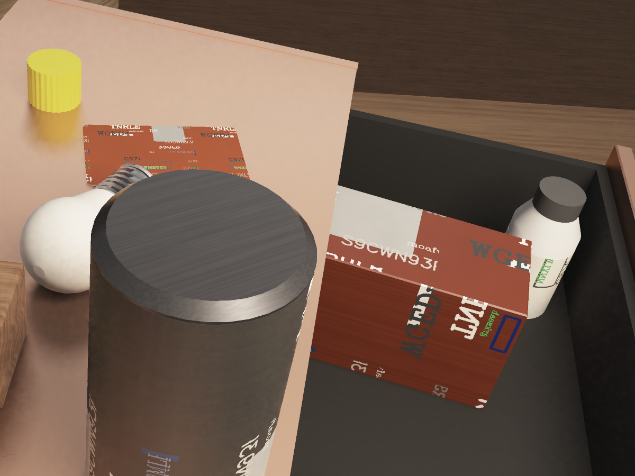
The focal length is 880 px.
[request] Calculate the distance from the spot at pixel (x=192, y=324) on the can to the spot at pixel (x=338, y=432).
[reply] 27.2cm or so.
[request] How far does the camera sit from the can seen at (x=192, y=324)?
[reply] Somewhere near 23.5cm.
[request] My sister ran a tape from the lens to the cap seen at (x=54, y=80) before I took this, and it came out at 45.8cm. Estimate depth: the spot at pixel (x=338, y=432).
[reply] It's 46.6cm away.
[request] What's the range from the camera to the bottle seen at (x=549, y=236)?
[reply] That's 52cm.
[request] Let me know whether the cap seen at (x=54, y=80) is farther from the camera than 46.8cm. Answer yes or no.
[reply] no
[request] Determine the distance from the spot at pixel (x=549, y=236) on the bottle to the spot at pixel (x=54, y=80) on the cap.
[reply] Straight line: 29.1cm.
